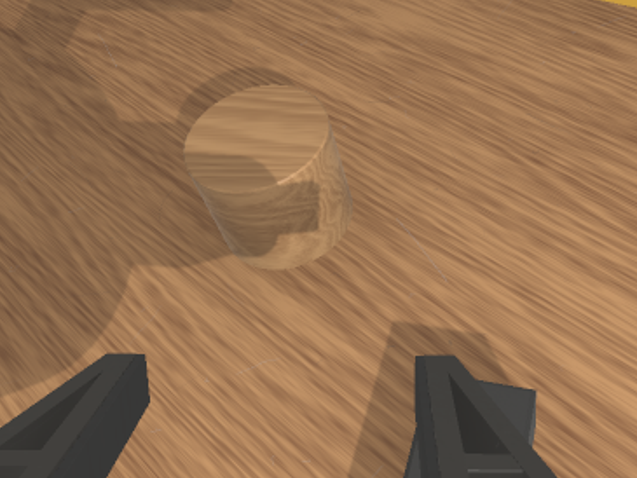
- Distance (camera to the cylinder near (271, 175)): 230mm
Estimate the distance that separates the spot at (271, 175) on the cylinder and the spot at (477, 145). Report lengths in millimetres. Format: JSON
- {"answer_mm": 90}
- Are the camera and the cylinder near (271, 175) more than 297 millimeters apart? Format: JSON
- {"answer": false}
